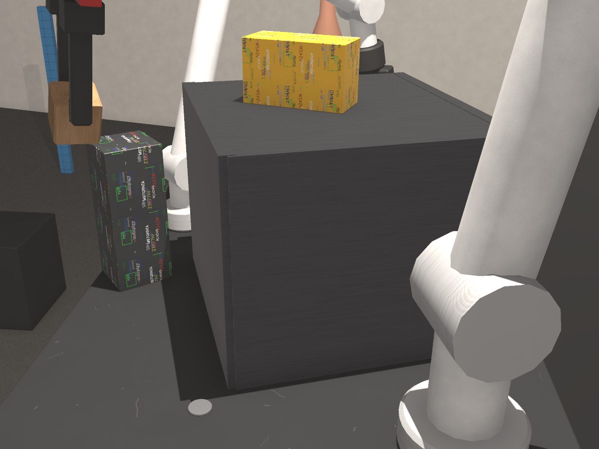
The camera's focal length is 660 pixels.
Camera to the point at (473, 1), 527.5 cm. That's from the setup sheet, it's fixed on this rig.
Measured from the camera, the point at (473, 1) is 527.5 cm away.
